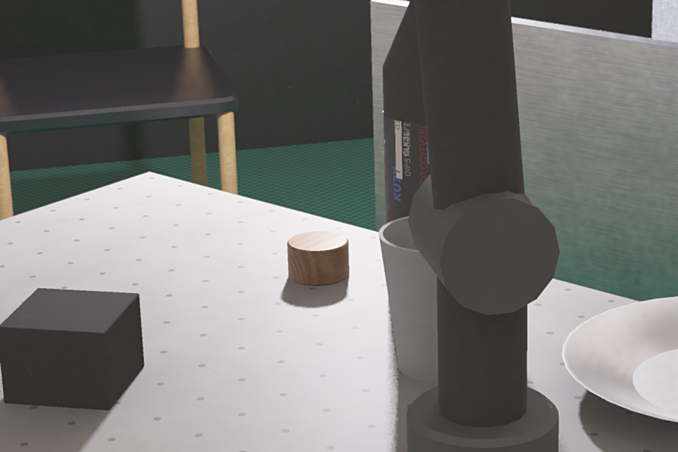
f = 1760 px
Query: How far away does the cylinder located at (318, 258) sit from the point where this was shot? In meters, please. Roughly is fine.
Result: 1.43 metres
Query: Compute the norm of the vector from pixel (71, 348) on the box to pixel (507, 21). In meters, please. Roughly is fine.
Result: 0.39 metres
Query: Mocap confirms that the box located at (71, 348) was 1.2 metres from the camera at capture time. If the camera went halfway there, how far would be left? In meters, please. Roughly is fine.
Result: 0.6 metres
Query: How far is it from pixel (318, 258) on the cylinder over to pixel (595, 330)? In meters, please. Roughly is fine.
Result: 0.25 metres
